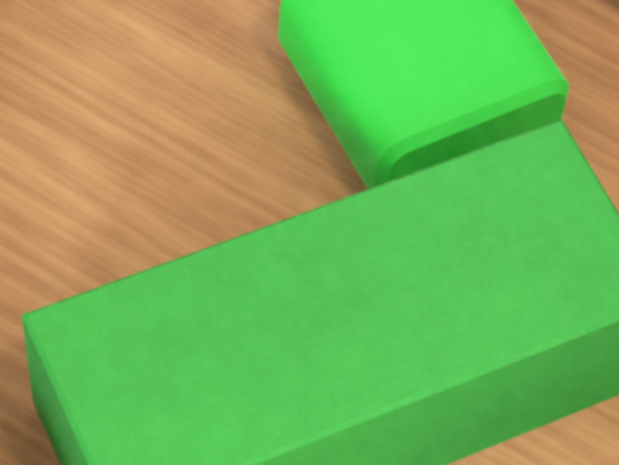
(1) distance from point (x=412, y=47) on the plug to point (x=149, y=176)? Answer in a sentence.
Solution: The vector from point (x=412, y=47) on the plug to point (x=149, y=176) has a length of 6 centimetres.
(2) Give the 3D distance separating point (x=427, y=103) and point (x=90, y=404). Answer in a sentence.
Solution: Point (x=427, y=103) and point (x=90, y=404) are 9 centimetres apart.
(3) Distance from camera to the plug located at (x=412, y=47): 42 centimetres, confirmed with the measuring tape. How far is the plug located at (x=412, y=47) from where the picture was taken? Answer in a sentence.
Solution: The depth of the plug located at (x=412, y=47) is 42 centimetres.
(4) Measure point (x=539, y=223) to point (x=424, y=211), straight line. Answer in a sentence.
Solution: Measured point to point, point (x=539, y=223) and point (x=424, y=211) are 2 centimetres apart.
